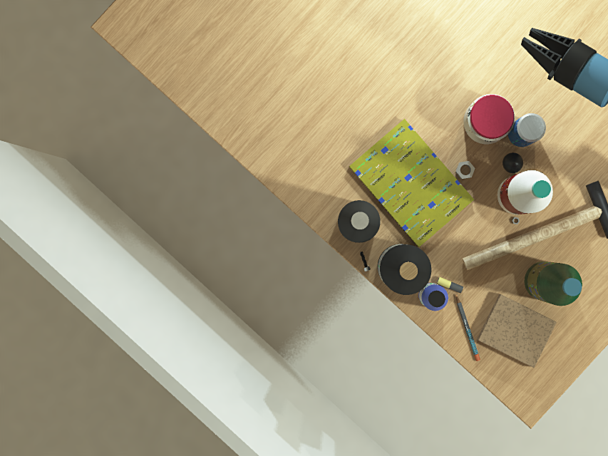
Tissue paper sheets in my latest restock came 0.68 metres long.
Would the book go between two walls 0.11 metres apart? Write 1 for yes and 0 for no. 0
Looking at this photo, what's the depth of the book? The depth is 2.38 metres.
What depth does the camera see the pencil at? Its depth is about 2.39 metres.
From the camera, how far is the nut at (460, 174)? I'd say 2.38 metres.
